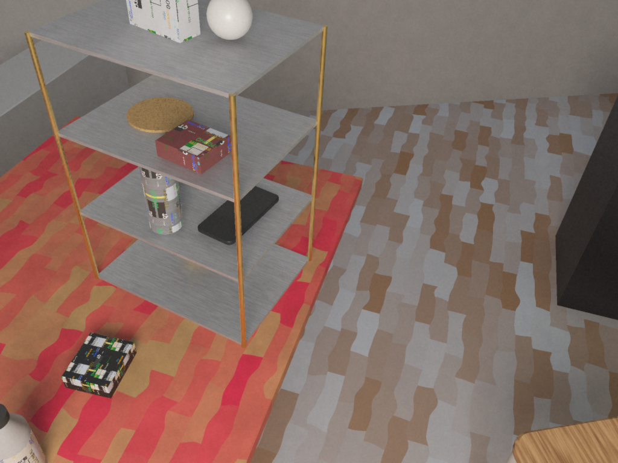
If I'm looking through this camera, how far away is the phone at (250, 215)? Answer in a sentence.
I'd say 94.5 cm.
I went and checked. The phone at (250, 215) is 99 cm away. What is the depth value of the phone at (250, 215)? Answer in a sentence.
It's 99 cm, as stated.
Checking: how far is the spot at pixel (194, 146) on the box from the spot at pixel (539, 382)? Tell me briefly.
Straight line: 156 cm.
